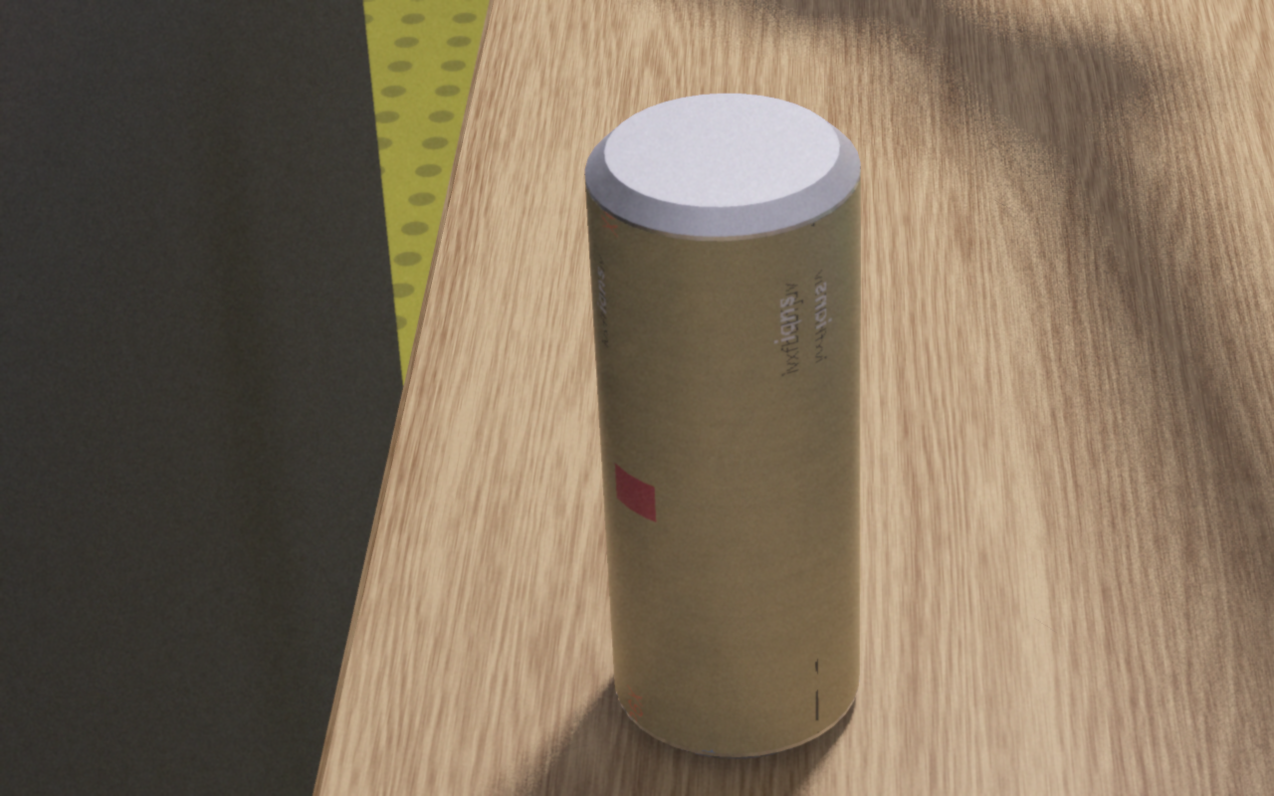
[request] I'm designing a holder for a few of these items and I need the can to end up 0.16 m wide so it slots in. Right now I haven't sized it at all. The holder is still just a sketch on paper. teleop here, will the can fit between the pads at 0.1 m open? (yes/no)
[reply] Yes
